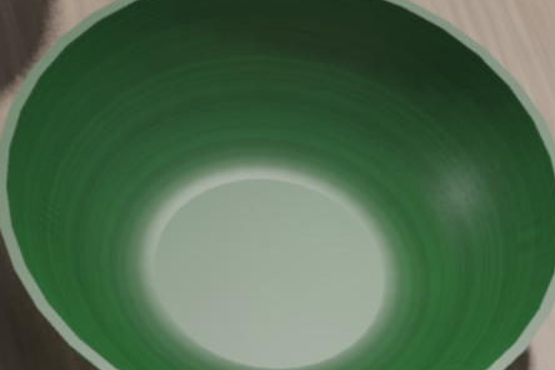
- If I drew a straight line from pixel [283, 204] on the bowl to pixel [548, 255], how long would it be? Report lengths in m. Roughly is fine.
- 0.08 m
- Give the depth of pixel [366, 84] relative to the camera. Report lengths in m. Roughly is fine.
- 0.94 m
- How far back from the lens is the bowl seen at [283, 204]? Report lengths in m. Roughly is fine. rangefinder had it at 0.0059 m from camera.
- Roughly 0.94 m. The 0.0059 m figure must have the wrong number or unit.
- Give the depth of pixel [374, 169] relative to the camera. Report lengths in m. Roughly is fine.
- 0.94 m
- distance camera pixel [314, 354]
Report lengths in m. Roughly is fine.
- 0.91 m
